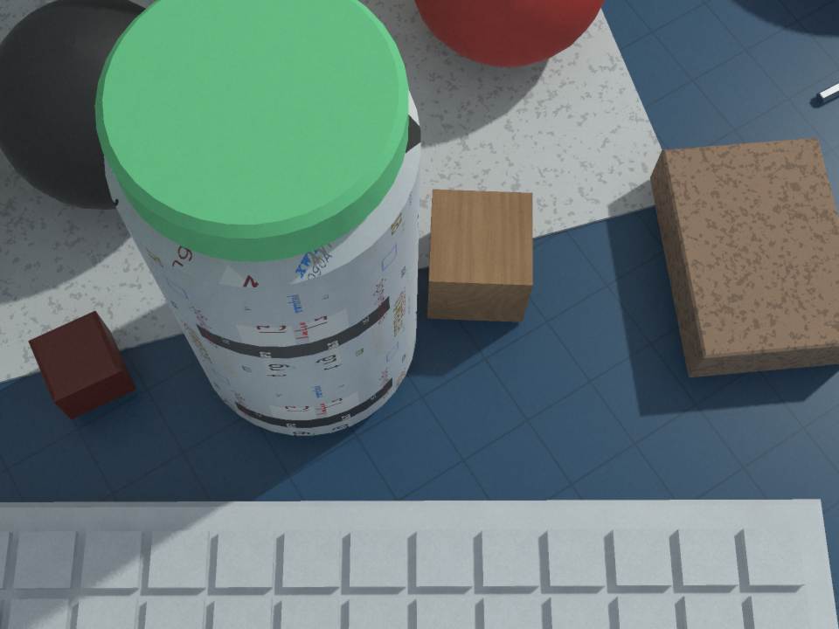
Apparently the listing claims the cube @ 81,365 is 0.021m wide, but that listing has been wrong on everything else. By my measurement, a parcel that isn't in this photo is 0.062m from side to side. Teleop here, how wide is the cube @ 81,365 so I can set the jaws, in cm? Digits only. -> 2.3
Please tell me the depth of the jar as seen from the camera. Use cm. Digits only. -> 21.4
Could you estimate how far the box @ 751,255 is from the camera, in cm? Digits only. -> 34.7
